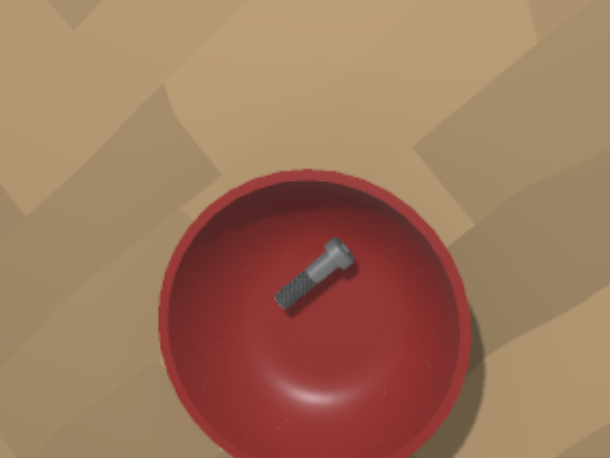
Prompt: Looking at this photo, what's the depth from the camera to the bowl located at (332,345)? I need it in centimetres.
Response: Roughly 25.4 centimeters.

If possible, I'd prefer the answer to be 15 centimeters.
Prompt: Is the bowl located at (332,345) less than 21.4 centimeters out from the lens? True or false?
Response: false

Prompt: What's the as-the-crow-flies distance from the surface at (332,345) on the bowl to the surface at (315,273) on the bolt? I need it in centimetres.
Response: Close to 2.5 centimeters.

